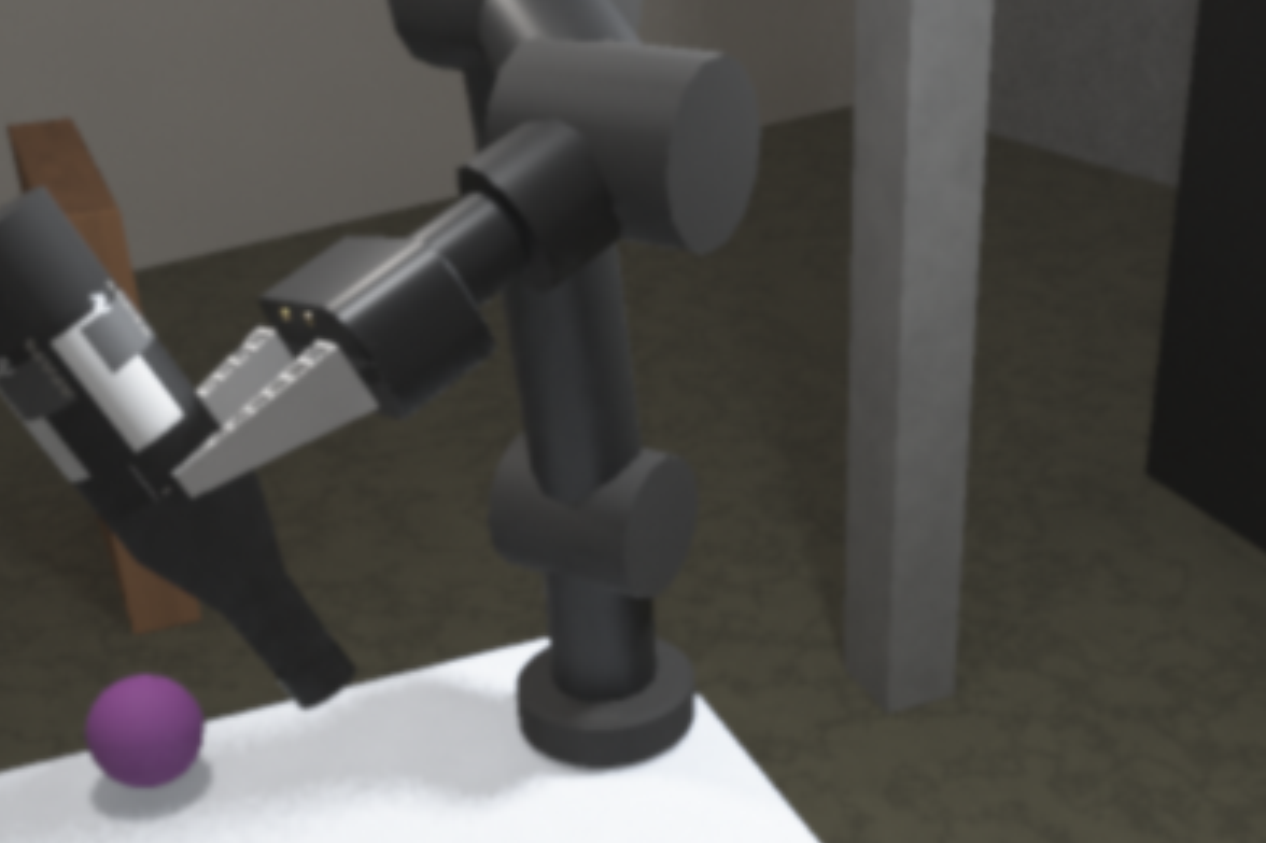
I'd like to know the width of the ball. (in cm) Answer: 6.2 cm
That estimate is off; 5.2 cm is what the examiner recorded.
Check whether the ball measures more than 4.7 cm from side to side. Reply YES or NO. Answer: YES
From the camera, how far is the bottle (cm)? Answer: 55.9 cm
